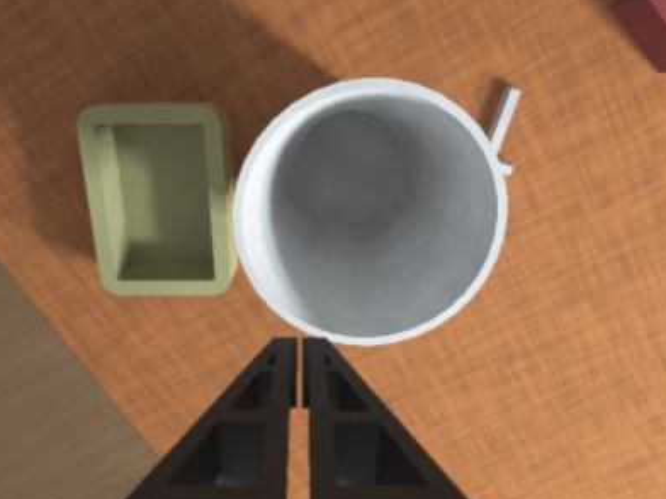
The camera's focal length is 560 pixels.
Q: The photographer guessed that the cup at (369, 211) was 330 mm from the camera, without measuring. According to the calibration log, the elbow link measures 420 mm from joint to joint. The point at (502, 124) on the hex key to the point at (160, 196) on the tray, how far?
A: Straight-line distance, the point at (502, 124) on the hex key to the point at (160, 196) on the tray: 177 mm.
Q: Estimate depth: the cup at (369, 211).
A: The depth of the cup at (369, 211) is 298 mm.
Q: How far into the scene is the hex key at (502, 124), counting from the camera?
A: Measured from the camera, the hex key at (502, 124) is 284 mm away.
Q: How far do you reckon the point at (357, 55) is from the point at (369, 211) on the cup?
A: The direct distance between the point at (369, 211) on the cup and the point at (357, 55) works out to 77 mm.
